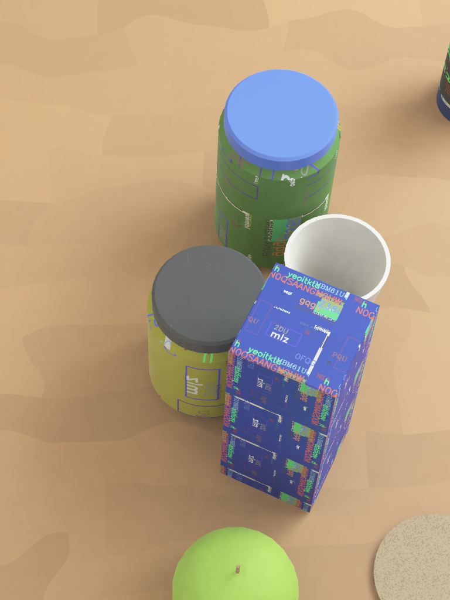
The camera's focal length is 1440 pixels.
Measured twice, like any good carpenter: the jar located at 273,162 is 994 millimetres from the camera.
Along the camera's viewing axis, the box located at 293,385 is 866 millimetres out.
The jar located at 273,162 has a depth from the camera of 994 millimetres.
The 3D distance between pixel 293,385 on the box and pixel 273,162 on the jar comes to 195 millimetres.
